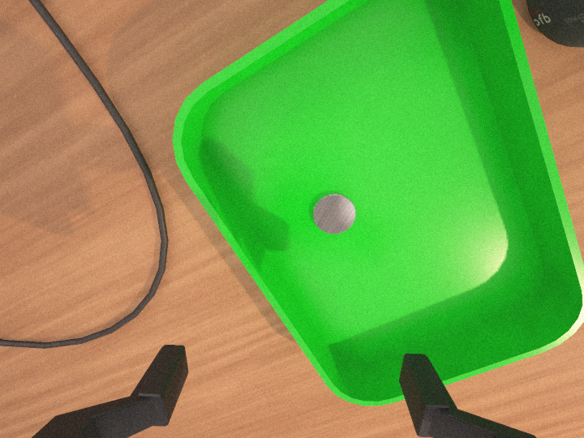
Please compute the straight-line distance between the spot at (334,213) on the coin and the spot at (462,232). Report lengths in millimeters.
Roughly 64 millimeters
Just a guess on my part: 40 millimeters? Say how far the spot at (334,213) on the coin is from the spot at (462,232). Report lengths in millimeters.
Roughly 64 millimeters
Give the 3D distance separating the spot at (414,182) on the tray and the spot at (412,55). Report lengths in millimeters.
Roughly 54 millimeters
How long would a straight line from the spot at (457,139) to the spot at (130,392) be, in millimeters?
Roughly 246 millimeters
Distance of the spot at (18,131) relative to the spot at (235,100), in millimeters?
Roughly 107 millimeters
